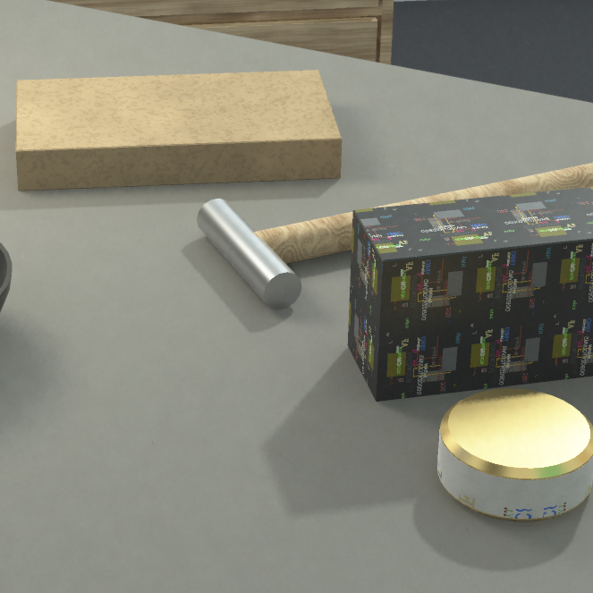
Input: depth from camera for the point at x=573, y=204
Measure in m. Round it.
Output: 1.13 metres
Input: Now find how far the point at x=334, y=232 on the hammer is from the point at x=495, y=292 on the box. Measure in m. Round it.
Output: 0.18 metres
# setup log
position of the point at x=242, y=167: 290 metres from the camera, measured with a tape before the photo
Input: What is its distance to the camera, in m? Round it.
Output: 290 metres can't be right. It looks like about 1.35 metres.
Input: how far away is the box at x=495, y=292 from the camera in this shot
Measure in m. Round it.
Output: 1.1 metres
